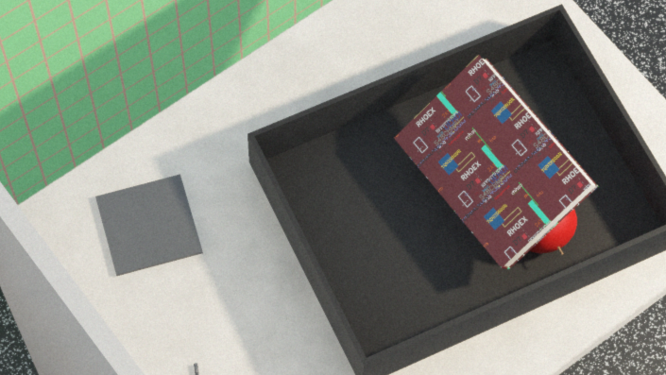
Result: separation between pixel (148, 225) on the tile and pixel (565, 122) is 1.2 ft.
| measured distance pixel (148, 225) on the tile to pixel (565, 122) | 1.2 ft |
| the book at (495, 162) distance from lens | 4.6 ft |
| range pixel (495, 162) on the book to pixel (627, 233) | 0.5 ft |
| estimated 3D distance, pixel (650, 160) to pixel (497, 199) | 0.4 ft |
